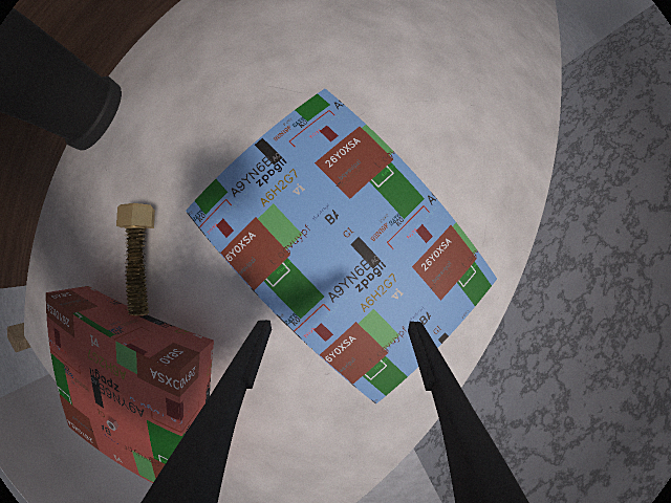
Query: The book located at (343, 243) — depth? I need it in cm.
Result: 17.6cm
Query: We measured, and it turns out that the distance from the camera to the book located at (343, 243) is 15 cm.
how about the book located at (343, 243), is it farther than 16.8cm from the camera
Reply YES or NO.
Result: NO
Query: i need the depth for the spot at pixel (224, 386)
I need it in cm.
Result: 5.8cm
